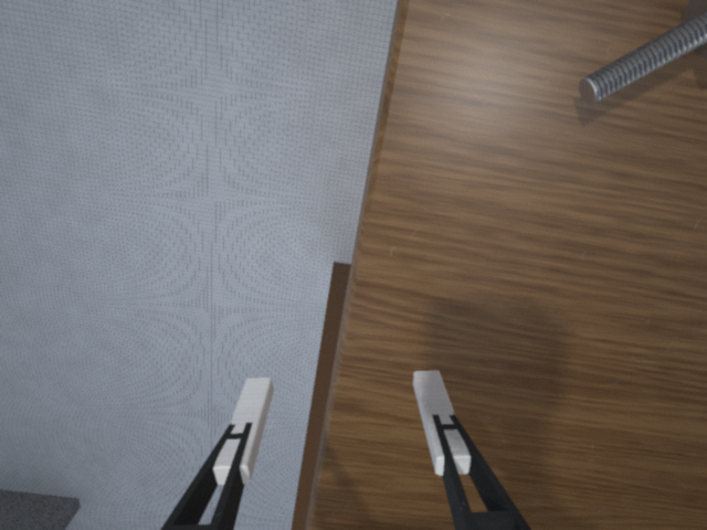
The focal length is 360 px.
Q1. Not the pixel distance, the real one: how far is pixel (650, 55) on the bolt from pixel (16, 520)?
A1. about 2129 mm

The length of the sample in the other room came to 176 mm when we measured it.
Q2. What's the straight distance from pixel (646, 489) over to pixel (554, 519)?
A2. about 48 mm

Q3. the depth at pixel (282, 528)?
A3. about 1542 mm

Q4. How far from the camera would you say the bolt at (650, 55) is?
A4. about 95 mm

